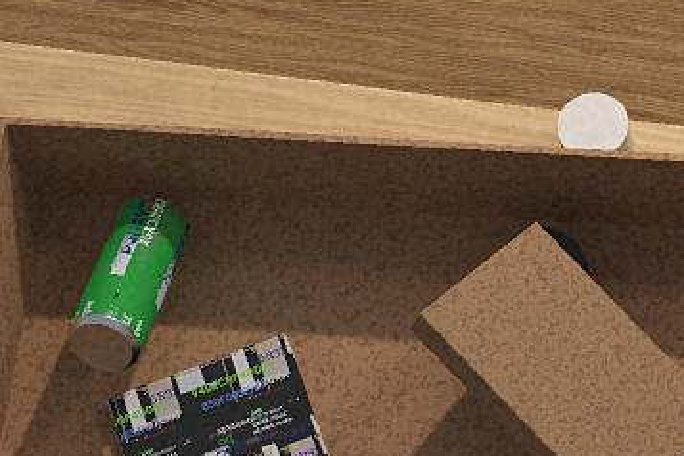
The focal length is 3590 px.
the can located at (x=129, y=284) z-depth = 2.51 m
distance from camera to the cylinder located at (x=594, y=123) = 2.56 m
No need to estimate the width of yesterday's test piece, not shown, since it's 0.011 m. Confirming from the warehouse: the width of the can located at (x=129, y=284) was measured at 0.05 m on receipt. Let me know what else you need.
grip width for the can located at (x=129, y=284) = 0.05 m
